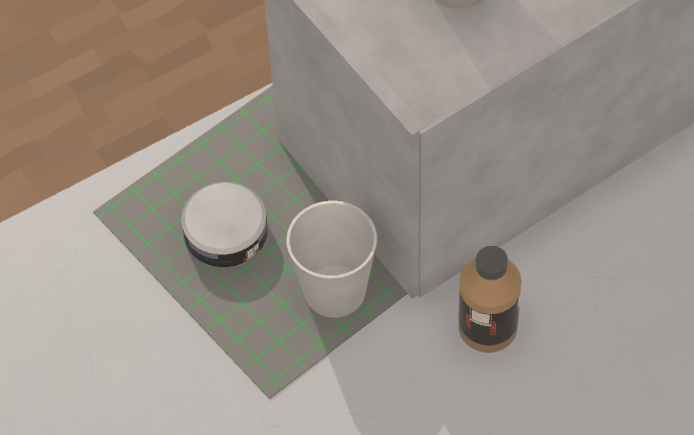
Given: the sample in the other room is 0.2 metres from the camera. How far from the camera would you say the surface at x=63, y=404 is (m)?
Roughly 2.19 metres
